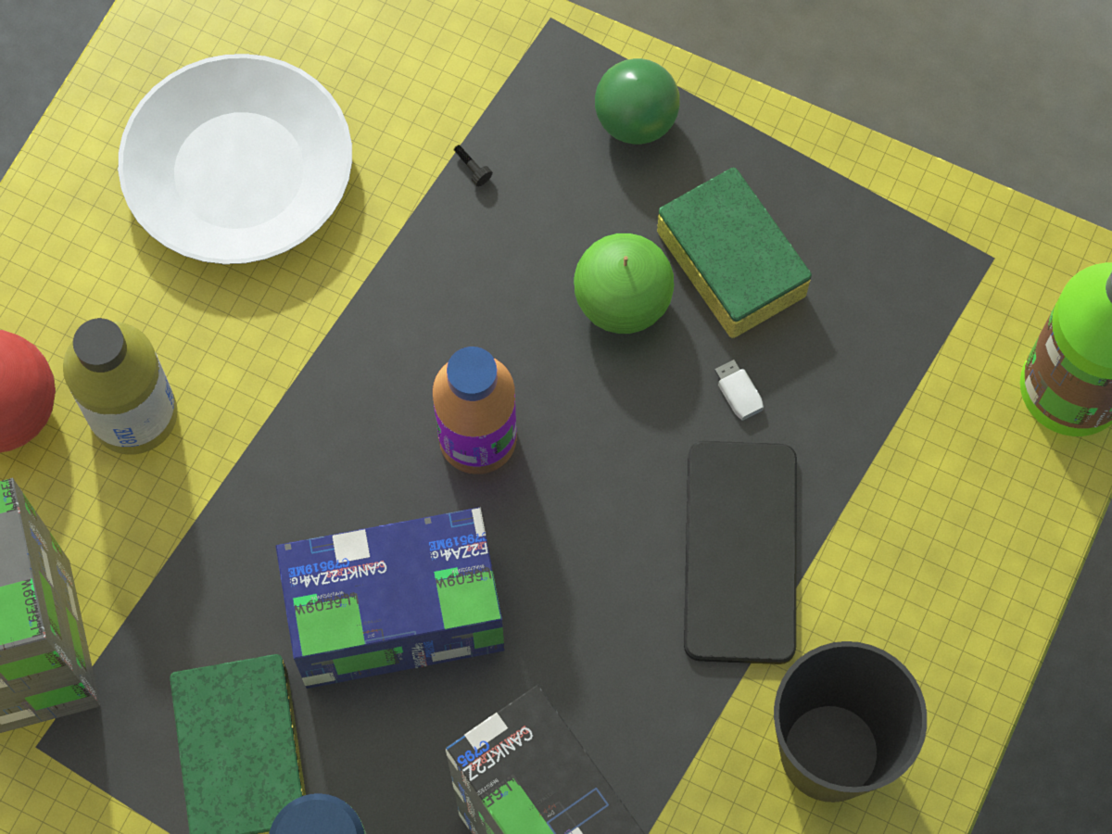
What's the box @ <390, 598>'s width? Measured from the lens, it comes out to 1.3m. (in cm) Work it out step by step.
Depth = 130.0 cm (as stated)
Edges: (288, 617), (493, 579)
Size in pixels = sqrt((493 - 288)^2 + (617 - 579)^2) = 208 px
Focal length ≈ 2270 px
Physical size = depth * size in pixels / focal length = 130.0 * 208 / 2270 = 11.9 cm
